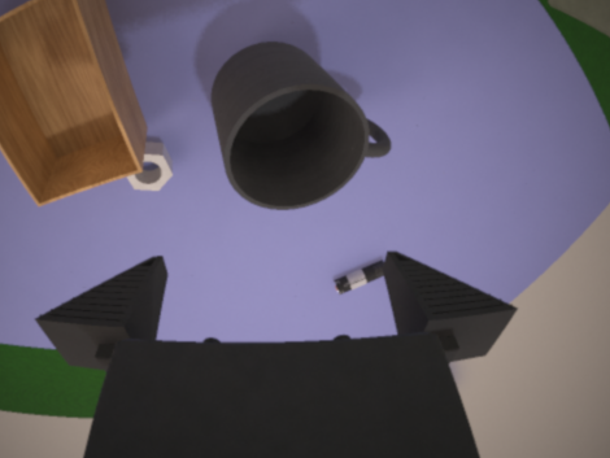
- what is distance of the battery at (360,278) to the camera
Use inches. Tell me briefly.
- The distance from the camera to the battery at (360,278) is 16.8 in.
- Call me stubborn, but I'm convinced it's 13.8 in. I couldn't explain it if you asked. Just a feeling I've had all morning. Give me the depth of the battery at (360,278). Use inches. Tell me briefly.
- Measured from the camera, the battery at (360,278) is 16.8 in away.
